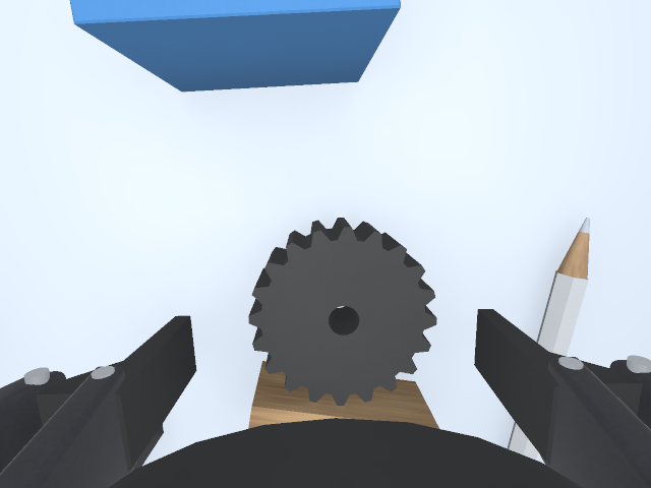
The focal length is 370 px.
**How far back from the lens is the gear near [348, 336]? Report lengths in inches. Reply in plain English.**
Its depth is about 4.4 inches.

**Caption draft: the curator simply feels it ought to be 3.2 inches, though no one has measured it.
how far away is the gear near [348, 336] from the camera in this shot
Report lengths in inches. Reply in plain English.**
The camera is 4.4 inches from the gear near [348, 336].

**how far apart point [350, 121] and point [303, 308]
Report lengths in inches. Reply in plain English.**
Just about 2.4 inches.

